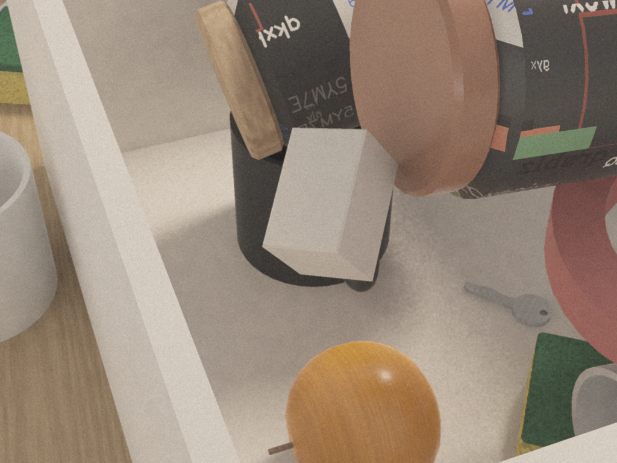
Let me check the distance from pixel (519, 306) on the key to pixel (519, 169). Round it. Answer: Approx. 0.21 meters
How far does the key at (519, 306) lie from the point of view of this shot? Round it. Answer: Approx. 0.51 meters
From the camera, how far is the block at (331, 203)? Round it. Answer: Approx. 0.3 meters
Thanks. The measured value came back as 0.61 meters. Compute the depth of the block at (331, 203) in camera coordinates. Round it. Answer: 0.61 meters
